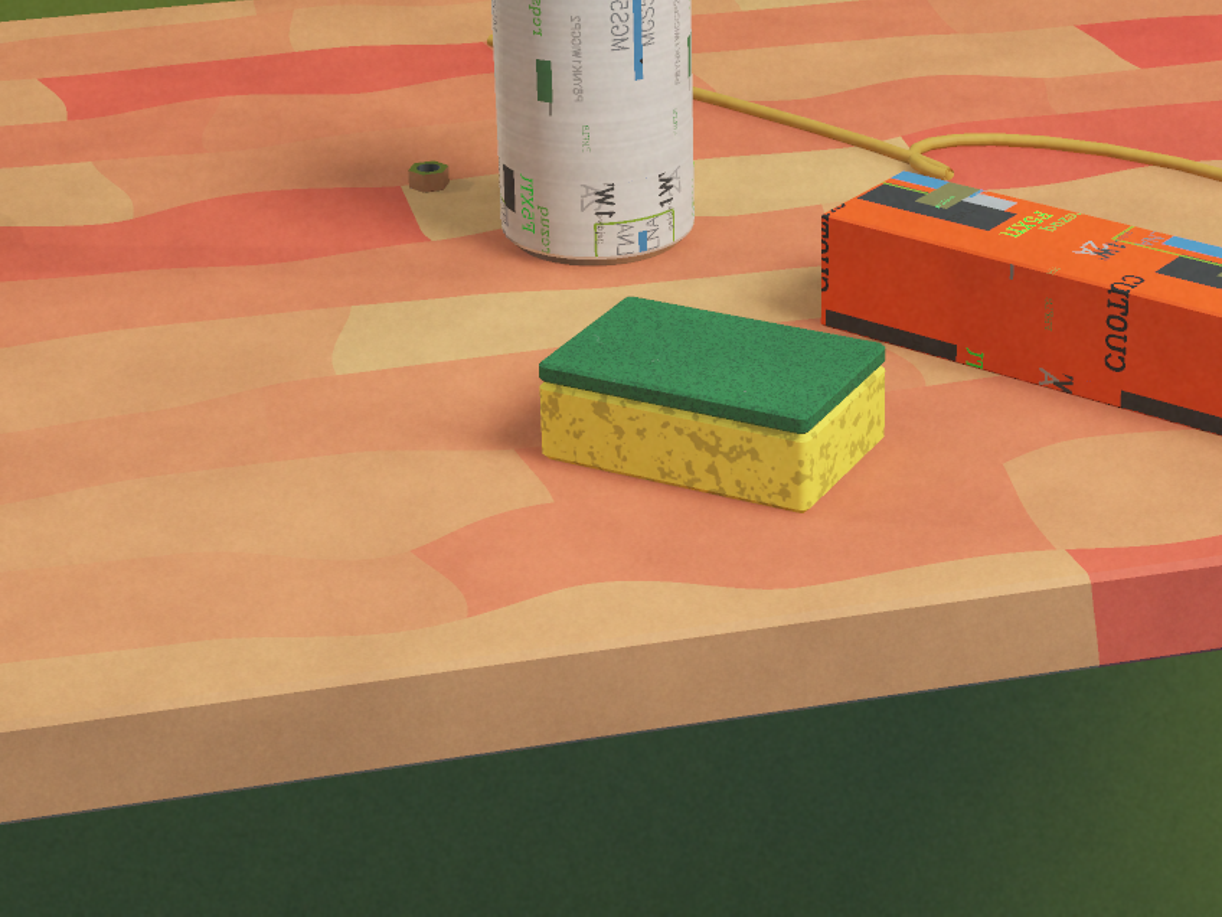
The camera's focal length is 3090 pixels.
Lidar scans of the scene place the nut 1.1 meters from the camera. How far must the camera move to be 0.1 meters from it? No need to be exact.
Going by the figure you gave, it's 1 meter.

